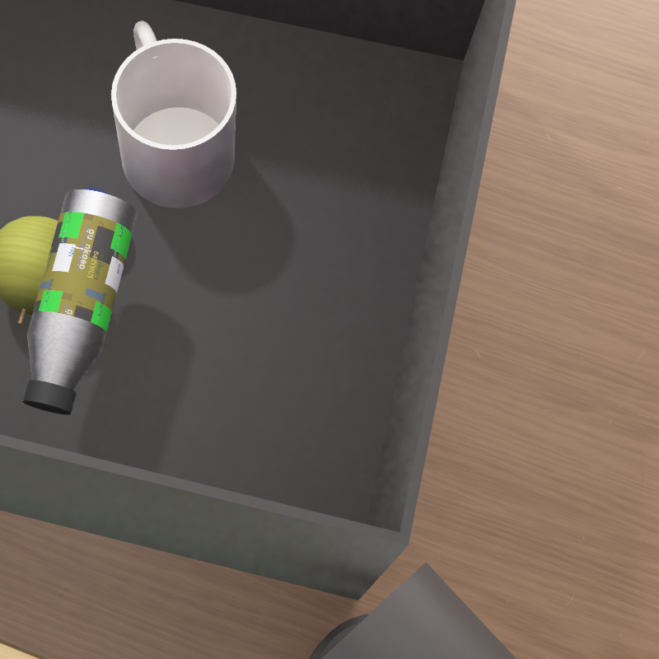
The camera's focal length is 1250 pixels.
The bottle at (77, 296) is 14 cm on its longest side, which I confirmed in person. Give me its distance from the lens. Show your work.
True span = 14.0 cm (as stated)
Opposite edges: (45, 410), (104, 193)
Span in pixels = sqrt((104 - 45)**2 + (410 - 193)**2) = 225 px
Depth = focal length * true span / span in pixels = 1250 * 14.0 / 225 = 77.8 cm
